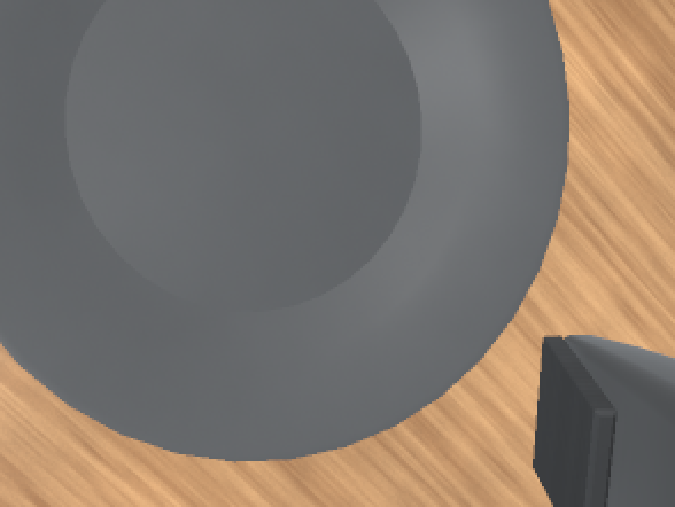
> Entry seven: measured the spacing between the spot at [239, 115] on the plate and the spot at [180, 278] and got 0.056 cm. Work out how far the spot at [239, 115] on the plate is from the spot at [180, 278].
I think there's been a mix-up: it looks like 0.056 metres, not 0.056 cm.
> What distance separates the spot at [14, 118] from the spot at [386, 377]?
Around 0.143 metres.
